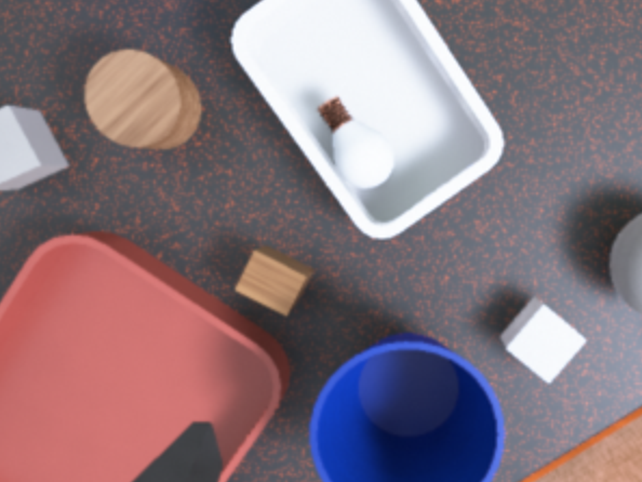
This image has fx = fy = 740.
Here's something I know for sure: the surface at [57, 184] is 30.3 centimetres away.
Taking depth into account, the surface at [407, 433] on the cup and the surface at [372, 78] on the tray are 13.7 centimetres apart.
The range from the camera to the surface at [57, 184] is 30.3 centimetres.
